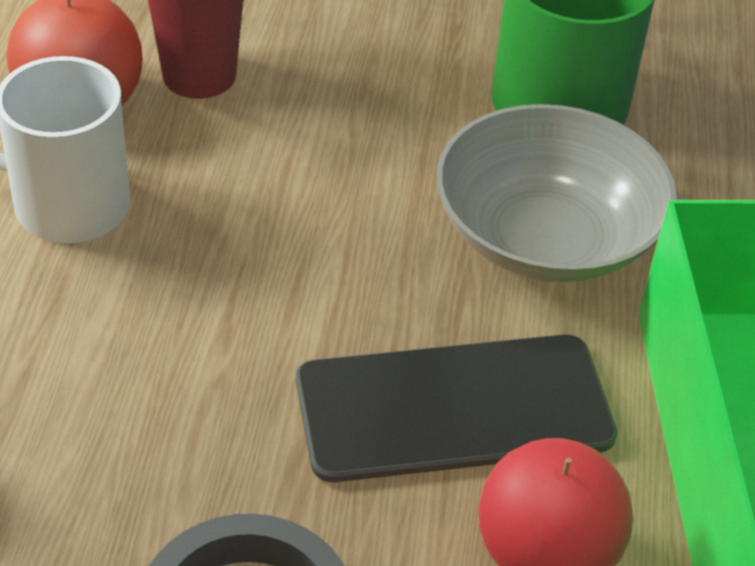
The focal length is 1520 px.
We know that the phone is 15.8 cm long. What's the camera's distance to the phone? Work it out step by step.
True size ≈ 15.8 cm, as given
Edge pixels: (303, 423), (602, 389)
Apparent size = sqrt((602 - 303)^2 + (423 - 389)^2) = 301 px
Distance = focal length * true size / apparent size = 1520 * 15.8 / 301 = 79.8 cm
